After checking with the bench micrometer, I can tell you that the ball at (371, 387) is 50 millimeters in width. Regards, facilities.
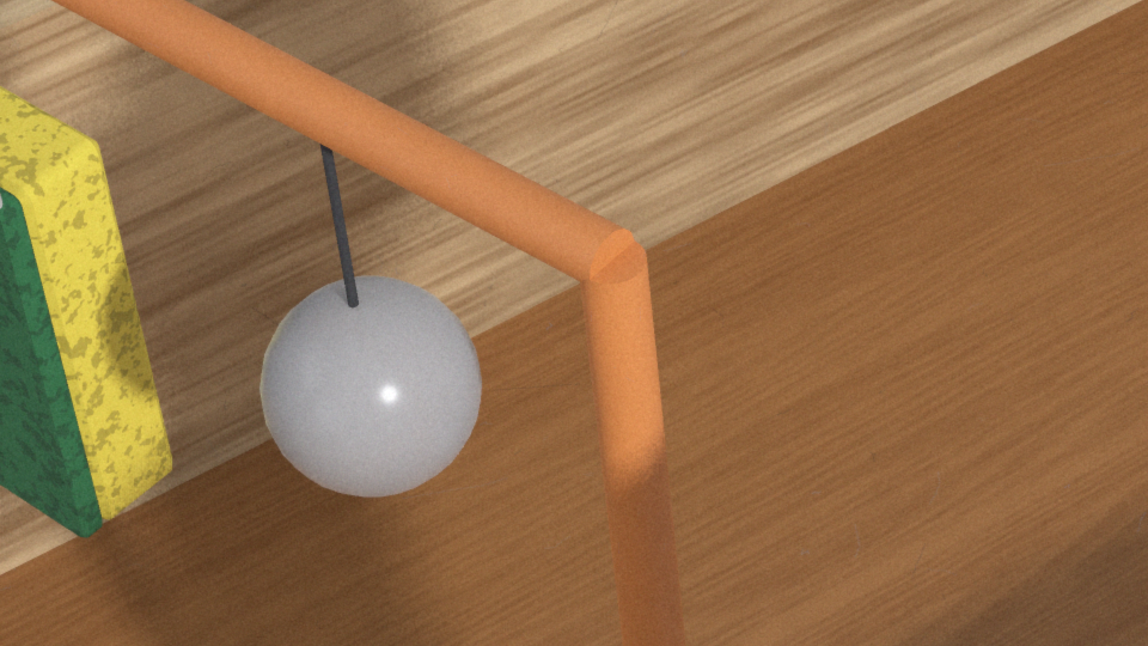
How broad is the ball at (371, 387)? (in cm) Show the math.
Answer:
True span = 5.0 cm (from the question)
Answer: 5.0 cm
